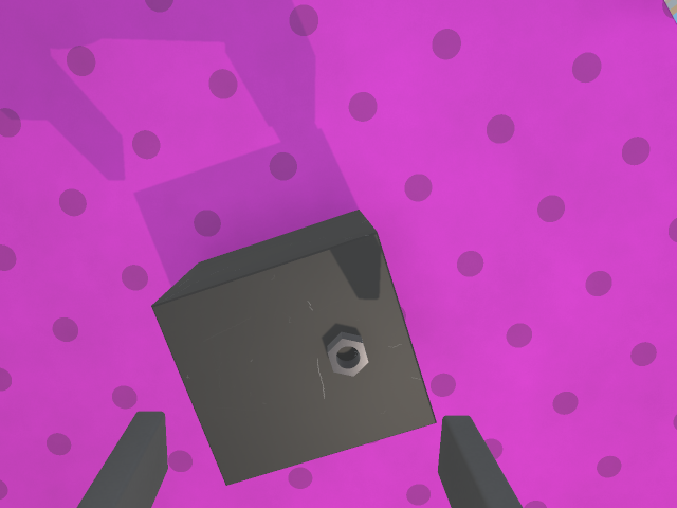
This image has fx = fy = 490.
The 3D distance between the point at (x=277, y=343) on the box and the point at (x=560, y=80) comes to 22.4 cm.
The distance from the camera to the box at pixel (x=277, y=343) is 22 cm.
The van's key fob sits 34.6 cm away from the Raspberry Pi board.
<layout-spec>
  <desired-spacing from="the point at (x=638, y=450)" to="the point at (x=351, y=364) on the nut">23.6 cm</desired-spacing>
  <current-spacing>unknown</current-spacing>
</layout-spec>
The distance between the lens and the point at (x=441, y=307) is 31.7 cm.
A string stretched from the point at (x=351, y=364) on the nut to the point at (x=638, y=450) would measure 24.9 cm.
